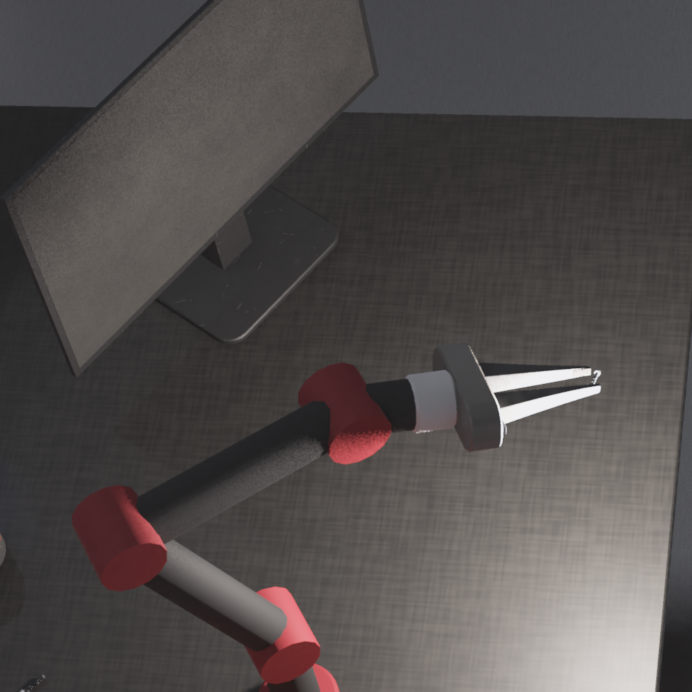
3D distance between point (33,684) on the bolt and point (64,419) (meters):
0.4
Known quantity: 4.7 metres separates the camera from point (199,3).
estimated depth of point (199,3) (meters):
4.7
